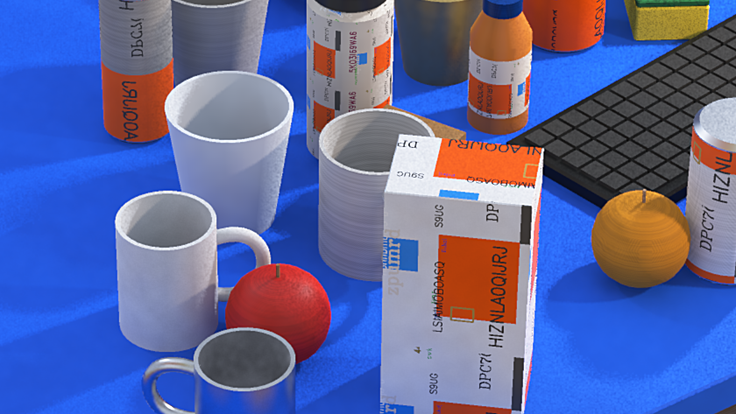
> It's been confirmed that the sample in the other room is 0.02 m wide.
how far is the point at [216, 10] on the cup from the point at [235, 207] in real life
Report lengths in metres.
0.18
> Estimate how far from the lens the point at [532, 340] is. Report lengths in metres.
2.11
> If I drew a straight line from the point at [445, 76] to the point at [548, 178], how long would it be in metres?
0.14
